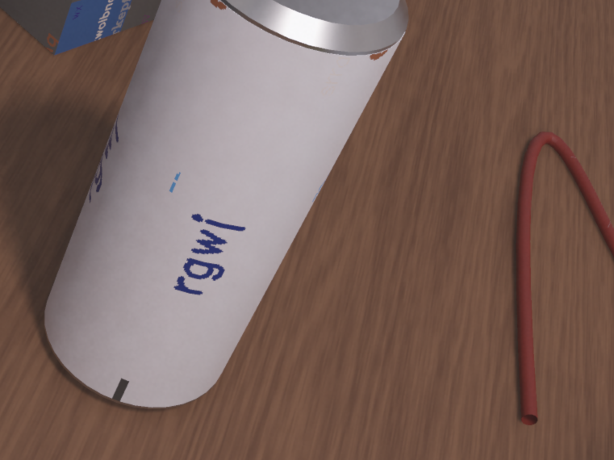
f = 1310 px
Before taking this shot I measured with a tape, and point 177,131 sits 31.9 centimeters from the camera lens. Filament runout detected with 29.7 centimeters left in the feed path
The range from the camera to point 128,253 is 34.6 centimeters.
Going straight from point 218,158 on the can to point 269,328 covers 12.4 centimeters.
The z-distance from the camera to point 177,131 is 31.9 centimeters.
